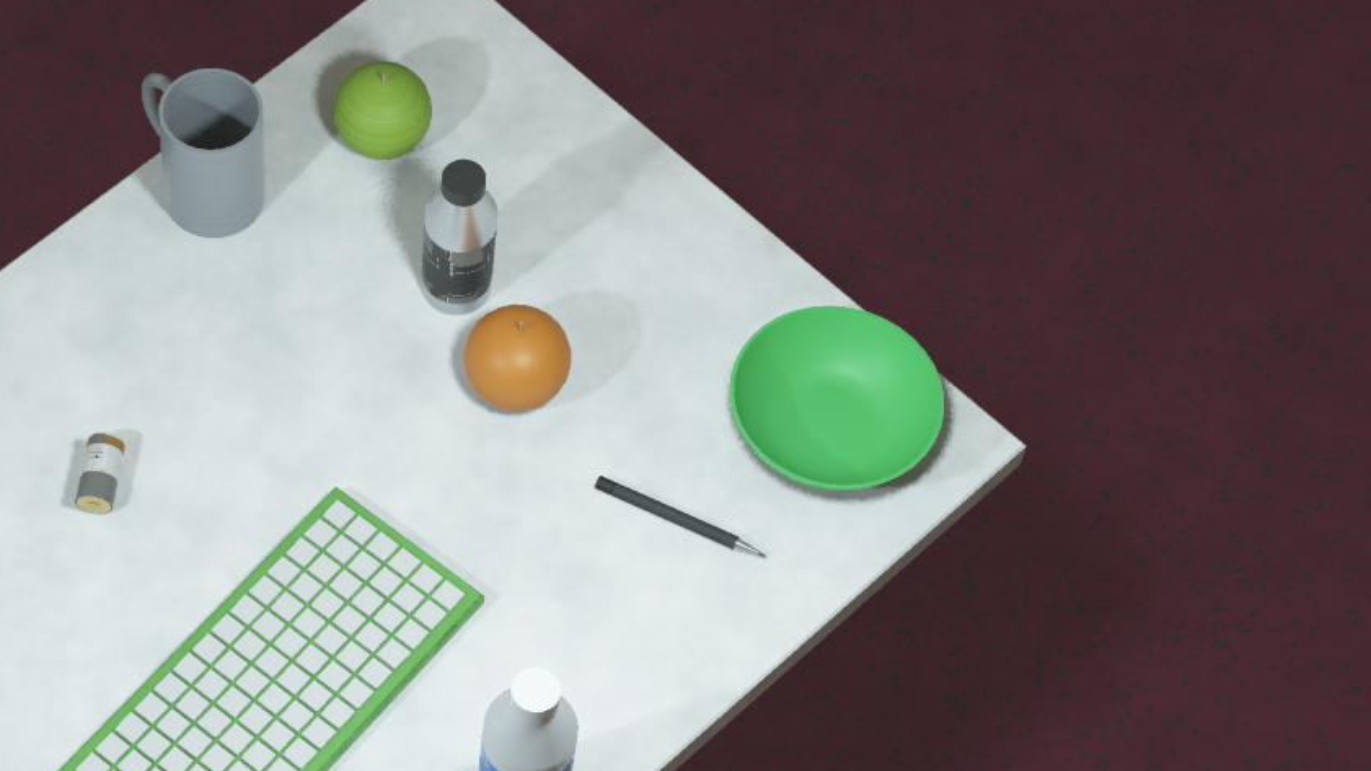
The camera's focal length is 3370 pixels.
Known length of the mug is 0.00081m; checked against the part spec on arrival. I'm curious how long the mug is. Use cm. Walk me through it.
0.00081m can't be right, so I'll go by the picture.
Depth ≈ 237.9 cm
Edge pixels: (199, 71), (215, 236)
Apparent size = √((215 - 199)² + (236 - 71)²) = 166 px
Actual size = depth · apparent size / focal length = 237.9 · 166 / 3370 = 11.7 cm
